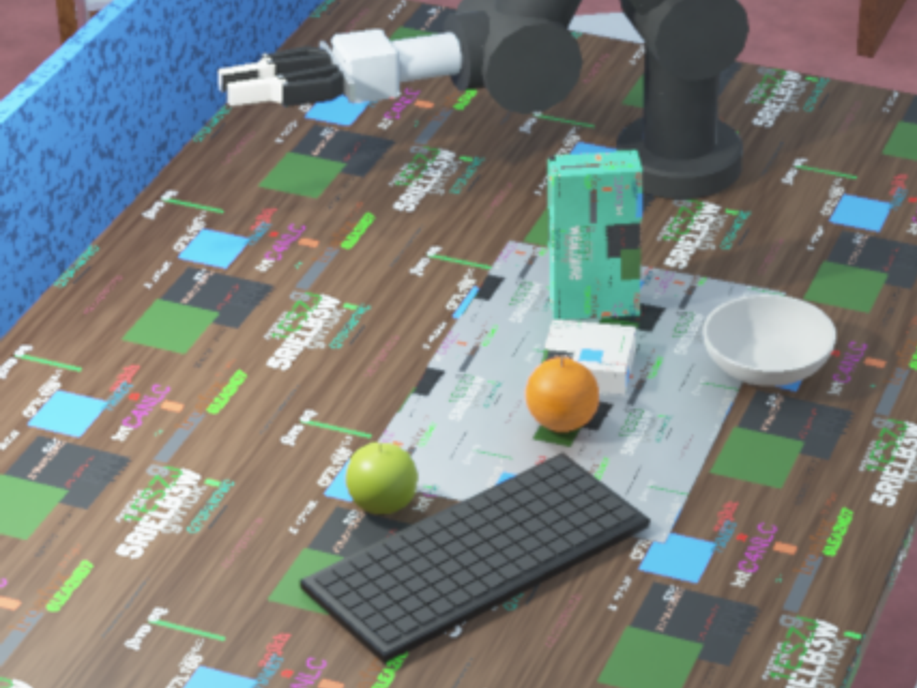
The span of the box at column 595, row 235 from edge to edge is 0.3 ft.
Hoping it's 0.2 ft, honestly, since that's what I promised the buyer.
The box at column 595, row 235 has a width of 0.3 ft.
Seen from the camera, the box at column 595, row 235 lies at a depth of 8.9 ft.
